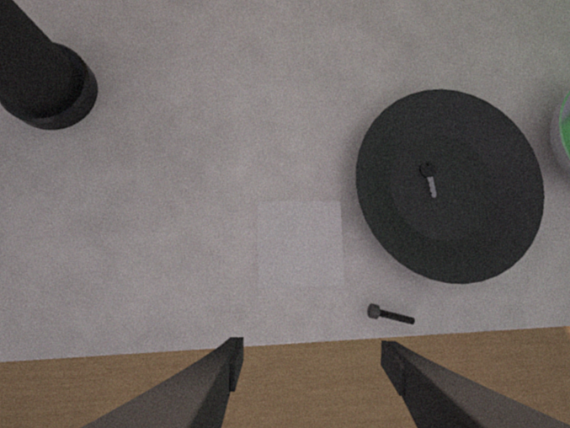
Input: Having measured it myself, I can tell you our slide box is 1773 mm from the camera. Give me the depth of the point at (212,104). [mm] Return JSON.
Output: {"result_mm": 331}
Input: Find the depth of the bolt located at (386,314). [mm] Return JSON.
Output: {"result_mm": 303}
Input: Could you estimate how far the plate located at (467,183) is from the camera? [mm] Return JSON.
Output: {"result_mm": 344}
